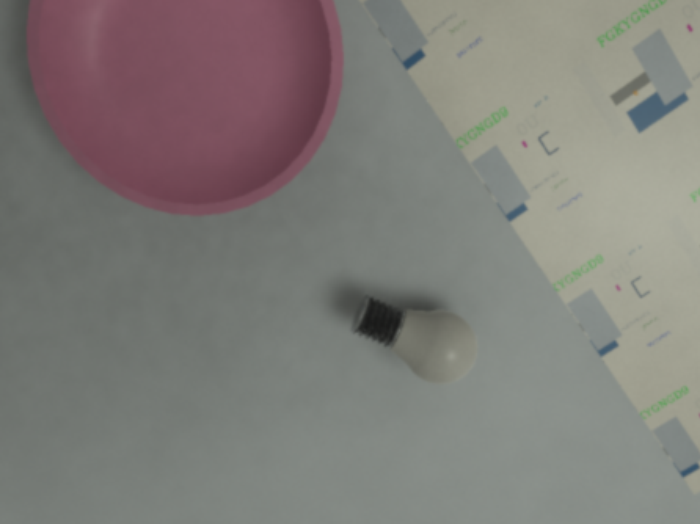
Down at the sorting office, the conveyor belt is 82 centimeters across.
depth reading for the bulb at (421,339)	18 centimeters
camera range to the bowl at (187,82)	17 centimeters
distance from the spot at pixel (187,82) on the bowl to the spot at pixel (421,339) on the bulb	9 centimeters
